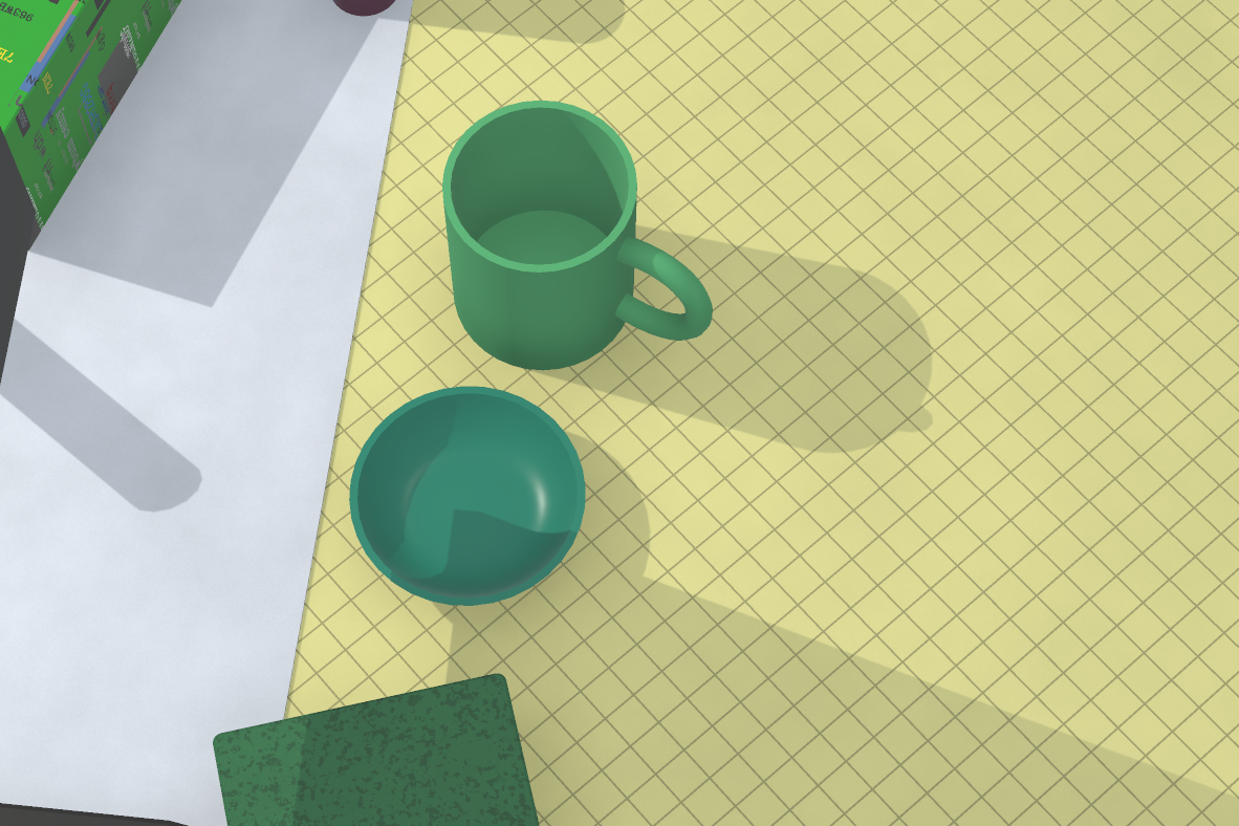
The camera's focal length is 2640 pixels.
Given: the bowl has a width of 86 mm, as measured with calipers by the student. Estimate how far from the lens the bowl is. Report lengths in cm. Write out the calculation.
True size = 8.6 cm (from the question)
Endpoints: (362, 548), (571, 443)
Size in the image = √((571 − 362)² + (548 − 443)²) = 234 px
Distance = focal length × true size / size in the image = 2640 × 8.6 / 234 = 97.0 cm
